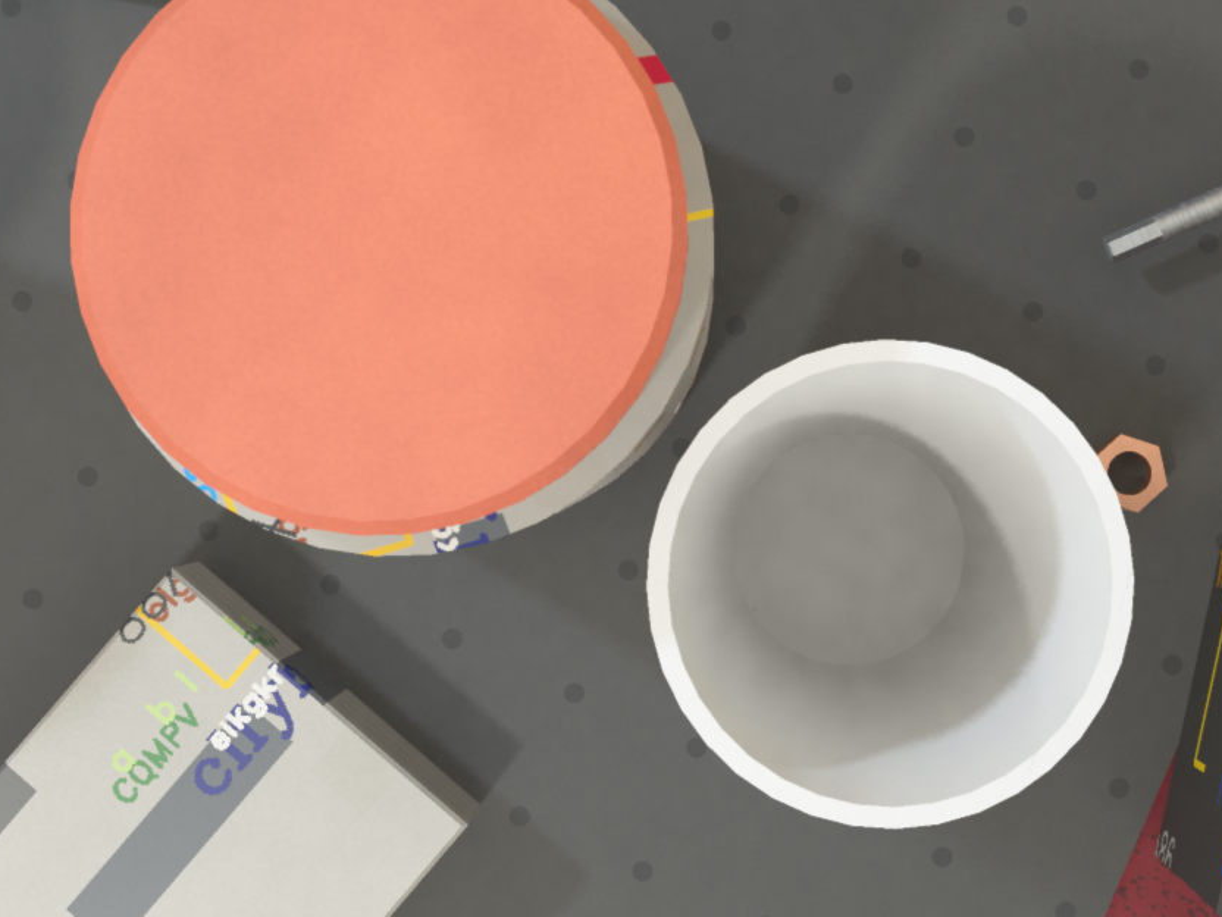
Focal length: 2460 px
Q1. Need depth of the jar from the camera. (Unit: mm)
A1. 323 mm, roughly.

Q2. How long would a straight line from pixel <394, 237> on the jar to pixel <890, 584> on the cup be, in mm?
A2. Estimated: 167 mm.

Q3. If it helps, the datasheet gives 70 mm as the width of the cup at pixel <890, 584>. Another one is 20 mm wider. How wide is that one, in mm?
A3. It works out to 90 mm.

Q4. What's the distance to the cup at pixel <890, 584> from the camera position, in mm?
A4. The depth is 461 mm.

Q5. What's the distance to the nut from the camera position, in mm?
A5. That's 459 mm.

